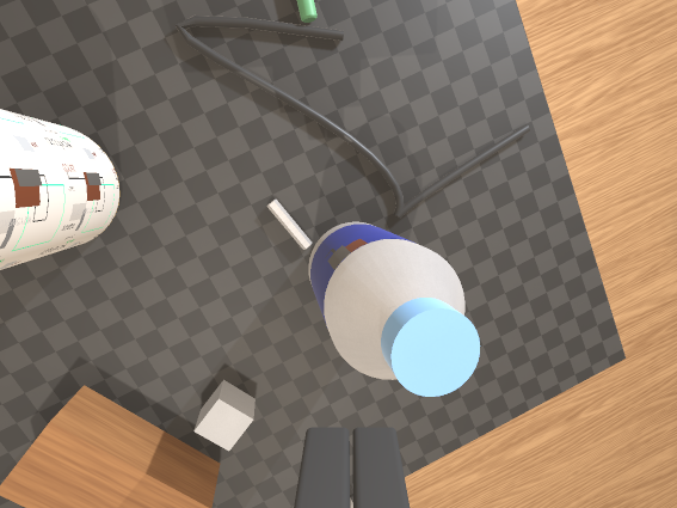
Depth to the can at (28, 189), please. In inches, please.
6 inches
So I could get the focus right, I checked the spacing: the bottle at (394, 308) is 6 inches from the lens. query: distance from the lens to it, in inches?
6 inches
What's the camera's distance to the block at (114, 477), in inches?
9 inches
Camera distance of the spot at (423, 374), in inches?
5 inches
